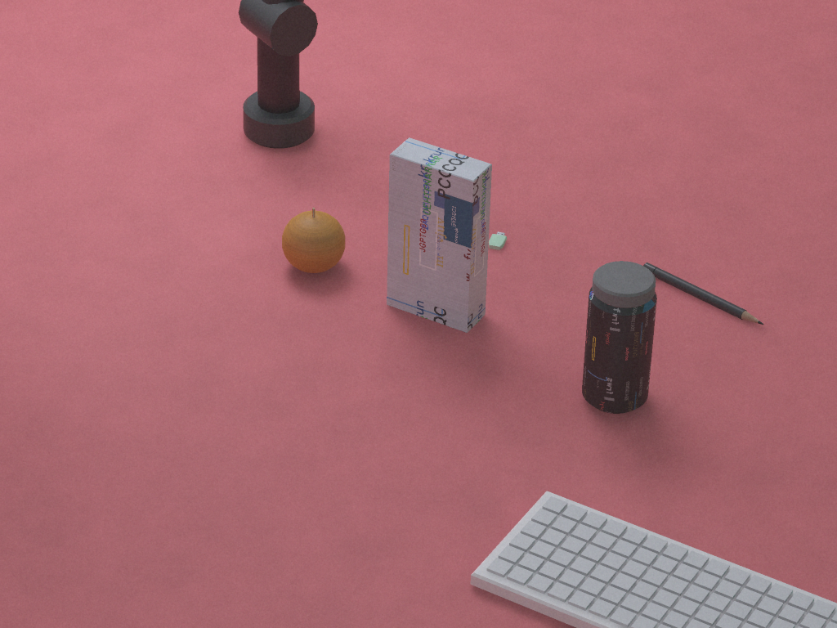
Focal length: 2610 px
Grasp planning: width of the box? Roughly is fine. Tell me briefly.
It's about 0.1m across.
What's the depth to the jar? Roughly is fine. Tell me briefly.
It's roughly 2.3m from the lens.
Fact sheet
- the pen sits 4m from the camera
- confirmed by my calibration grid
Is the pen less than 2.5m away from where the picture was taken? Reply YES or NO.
NO
